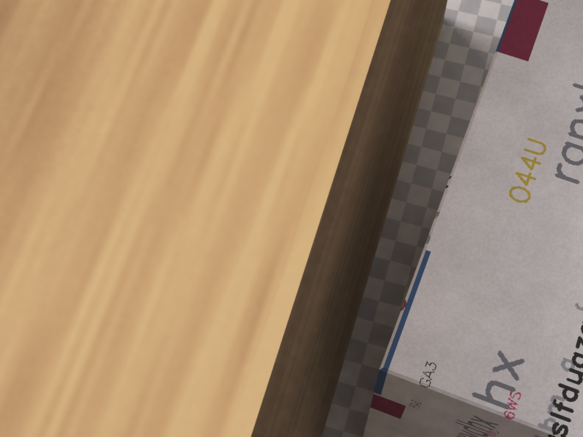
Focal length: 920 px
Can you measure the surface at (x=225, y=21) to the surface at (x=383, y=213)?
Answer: About 25.5 centimeters.
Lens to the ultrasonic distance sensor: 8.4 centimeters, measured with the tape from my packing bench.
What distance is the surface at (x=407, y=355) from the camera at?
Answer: About 24.7 centimeters.
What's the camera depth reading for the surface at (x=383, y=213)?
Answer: About 45.9 centimeters.
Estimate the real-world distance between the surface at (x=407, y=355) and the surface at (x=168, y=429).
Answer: About 8.6 centimeters.
